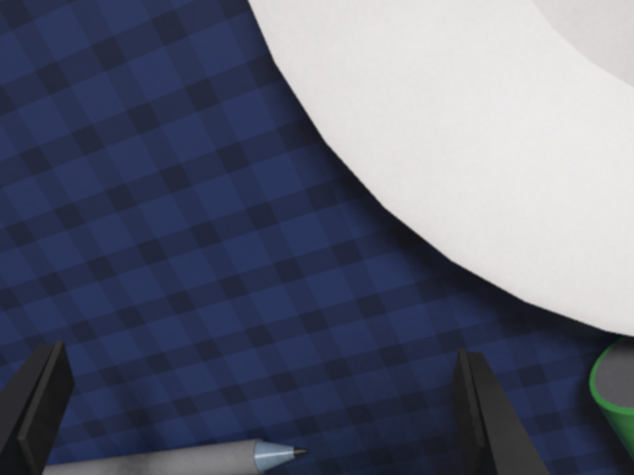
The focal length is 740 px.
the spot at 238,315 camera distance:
18 cm
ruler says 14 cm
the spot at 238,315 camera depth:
14 cm
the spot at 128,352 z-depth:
15 cm
